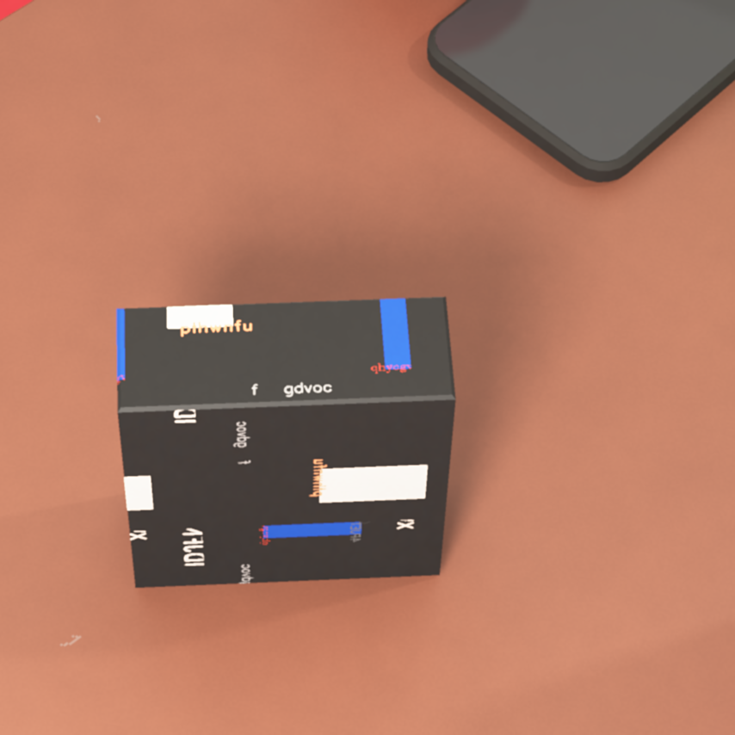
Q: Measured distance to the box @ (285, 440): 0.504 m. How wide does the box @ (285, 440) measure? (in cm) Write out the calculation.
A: Depth ≈ 50.4 cm (your figure)
Endpoints: (121, 448), (452, 436)
Size in pixels = sqrt((452 - 121)^2 + (448 - 436)^2) = 331 px
Focal length ≈ 2640 px
Real size = depth * size in pixels / focal length = 50.4 * 331 / 2640 = 6.3 cm
